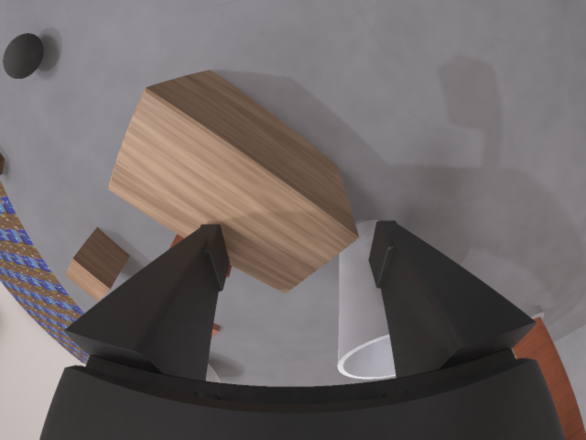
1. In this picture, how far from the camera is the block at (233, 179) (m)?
0.083 m
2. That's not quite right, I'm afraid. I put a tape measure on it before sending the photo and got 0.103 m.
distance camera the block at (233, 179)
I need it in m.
0.103 m
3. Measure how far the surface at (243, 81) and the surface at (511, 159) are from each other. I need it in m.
0.244 m
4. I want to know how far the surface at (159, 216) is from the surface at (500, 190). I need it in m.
0.286 m
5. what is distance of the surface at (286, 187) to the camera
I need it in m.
0.105 m
